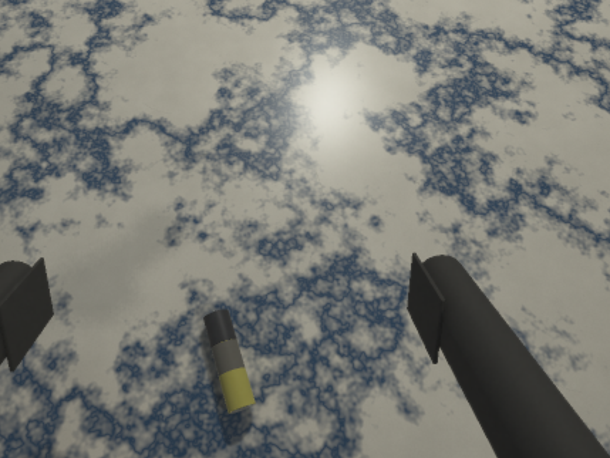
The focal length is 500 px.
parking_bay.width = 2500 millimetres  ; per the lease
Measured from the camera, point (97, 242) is 291 millimetres away.
